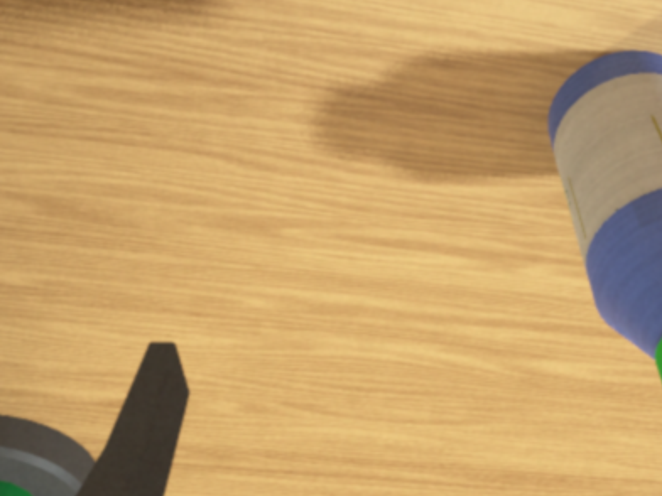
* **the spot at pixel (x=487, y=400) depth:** 38.8 centimetres
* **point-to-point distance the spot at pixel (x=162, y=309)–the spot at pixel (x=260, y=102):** 11.7 centimetres
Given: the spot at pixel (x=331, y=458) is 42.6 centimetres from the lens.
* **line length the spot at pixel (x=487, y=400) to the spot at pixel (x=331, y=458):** 9.1 centimetres
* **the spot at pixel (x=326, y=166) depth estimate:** 29.5 centimetres
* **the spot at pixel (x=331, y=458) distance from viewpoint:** 42.6 centimetres
